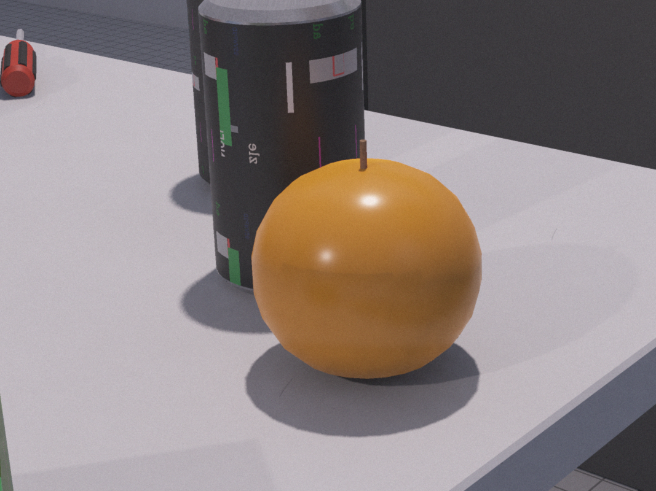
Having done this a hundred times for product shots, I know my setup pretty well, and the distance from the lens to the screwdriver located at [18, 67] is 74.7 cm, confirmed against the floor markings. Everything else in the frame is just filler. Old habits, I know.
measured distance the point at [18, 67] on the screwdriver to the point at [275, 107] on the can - 31.9 cm.
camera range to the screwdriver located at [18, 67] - 74.7 cm.
